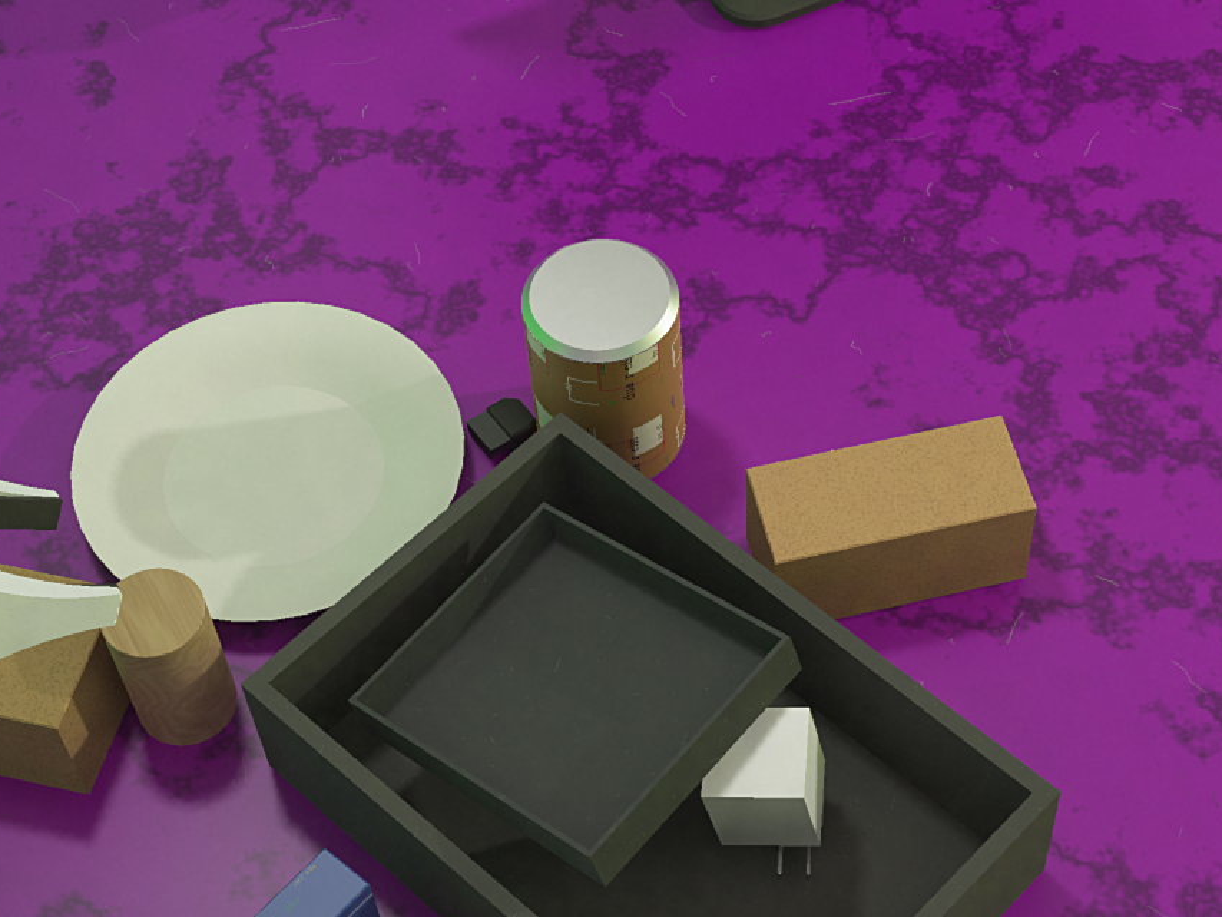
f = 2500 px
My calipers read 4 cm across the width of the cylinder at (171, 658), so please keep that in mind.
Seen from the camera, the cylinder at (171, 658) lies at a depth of 98 cm.
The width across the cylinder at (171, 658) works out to 4 cm.
